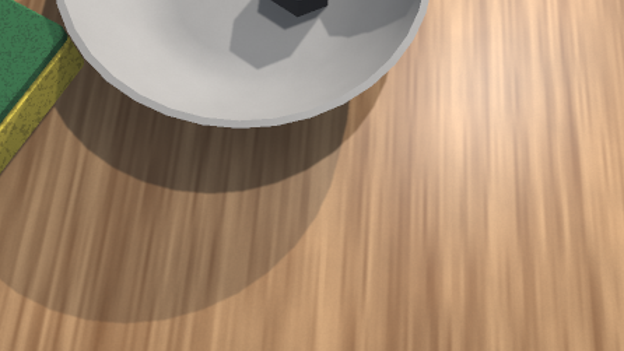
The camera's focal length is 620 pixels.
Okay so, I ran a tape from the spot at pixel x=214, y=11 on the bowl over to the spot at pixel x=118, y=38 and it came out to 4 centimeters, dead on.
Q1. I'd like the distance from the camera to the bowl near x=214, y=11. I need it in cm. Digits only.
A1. 24.3

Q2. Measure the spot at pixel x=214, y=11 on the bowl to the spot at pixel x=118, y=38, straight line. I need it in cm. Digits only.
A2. 4

